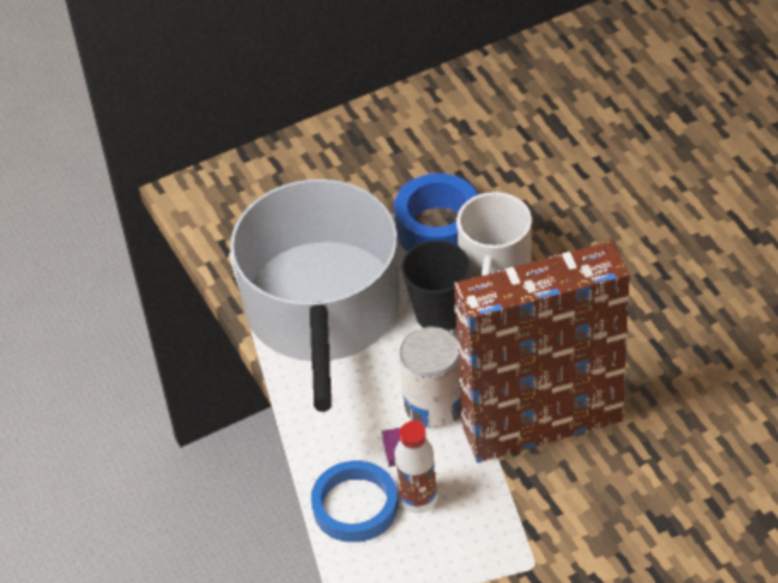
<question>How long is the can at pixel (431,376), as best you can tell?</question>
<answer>around 0.12 m</answer>
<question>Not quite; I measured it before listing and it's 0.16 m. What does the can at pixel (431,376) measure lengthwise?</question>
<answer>0.16 m</answer>
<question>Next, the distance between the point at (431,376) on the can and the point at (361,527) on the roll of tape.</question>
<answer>around 0.25 m</answer>
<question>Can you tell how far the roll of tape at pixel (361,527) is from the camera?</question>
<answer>around 3.06 m</answer>
